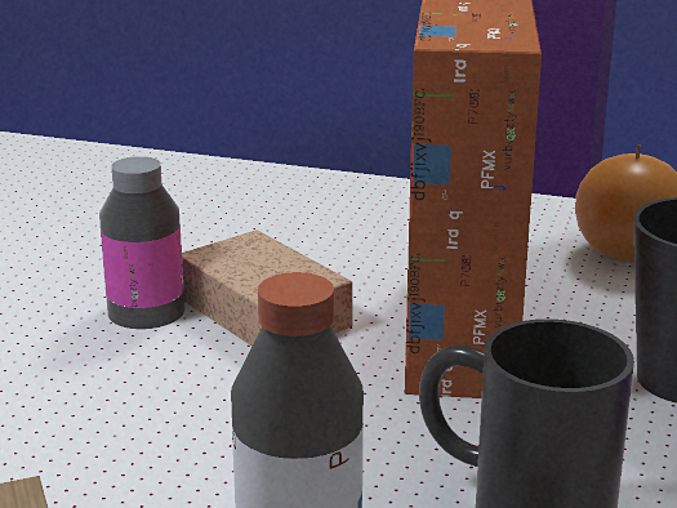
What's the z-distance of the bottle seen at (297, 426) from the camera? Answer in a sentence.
The bottle seen at (297, 426) is at a depth of 18.8 inches.

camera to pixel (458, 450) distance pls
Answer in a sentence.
The z-distance from the camera to pixel (458, 450) is 23.9 inches.

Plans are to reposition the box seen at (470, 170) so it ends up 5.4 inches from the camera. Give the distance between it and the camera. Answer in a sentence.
The distance between the lens and the box seen at (470, 170) is 25.2 inches.

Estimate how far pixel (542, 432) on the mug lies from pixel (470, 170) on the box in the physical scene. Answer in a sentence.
The vector from pixel (470, 170) on the box to pixel (542, 432) on the mug has a length of 6.2 inches.

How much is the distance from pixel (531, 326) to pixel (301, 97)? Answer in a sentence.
In the real scene, pixel (531, 326) and pixel (301, 97) are separated by 108.2 inches, point to point.

